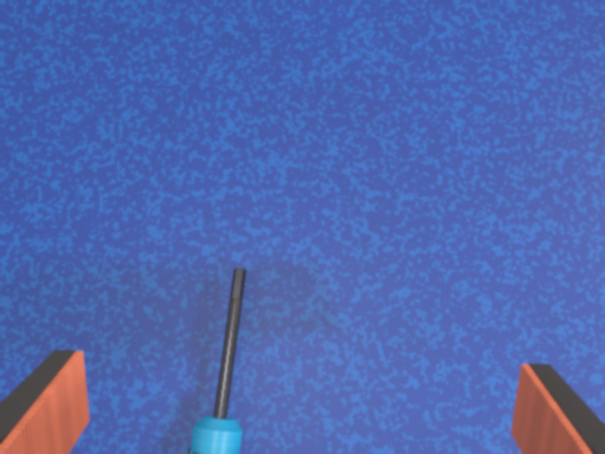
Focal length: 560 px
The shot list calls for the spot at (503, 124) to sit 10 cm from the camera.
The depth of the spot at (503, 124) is 21 cm.
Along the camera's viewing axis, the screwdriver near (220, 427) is 17 cm out.
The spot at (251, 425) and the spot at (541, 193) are 13 cm apart.
